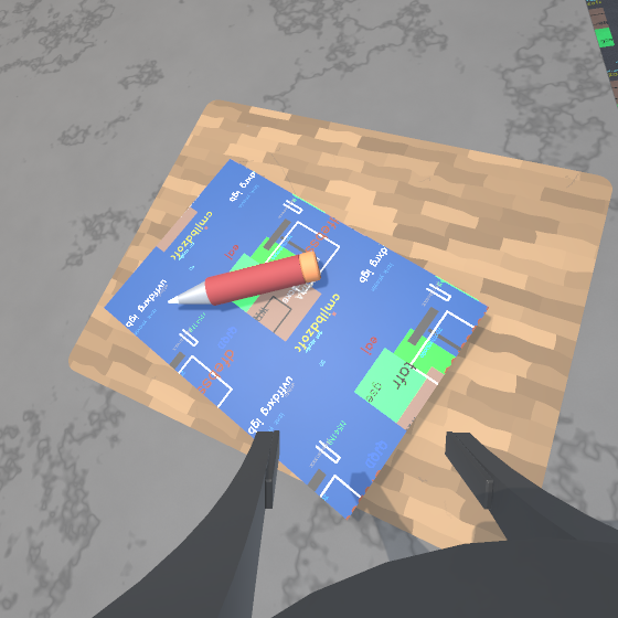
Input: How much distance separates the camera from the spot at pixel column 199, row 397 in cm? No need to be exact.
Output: 24cm
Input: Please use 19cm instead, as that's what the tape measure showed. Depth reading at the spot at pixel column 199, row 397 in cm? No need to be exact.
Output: 19cm
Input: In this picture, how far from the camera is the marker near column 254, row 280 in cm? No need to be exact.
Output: 17cm
